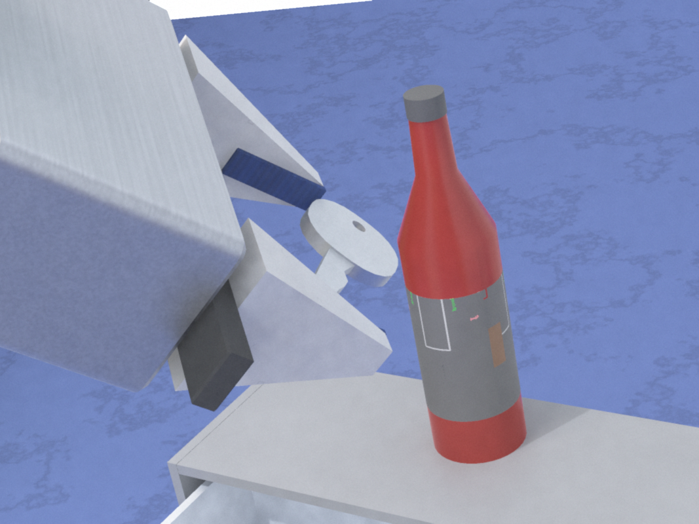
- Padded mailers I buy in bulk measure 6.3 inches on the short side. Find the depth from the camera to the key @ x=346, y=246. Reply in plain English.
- Estimated at 14.3 inches.
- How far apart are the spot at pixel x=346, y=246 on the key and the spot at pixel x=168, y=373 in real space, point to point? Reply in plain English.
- The distance is about 88.7 inches.
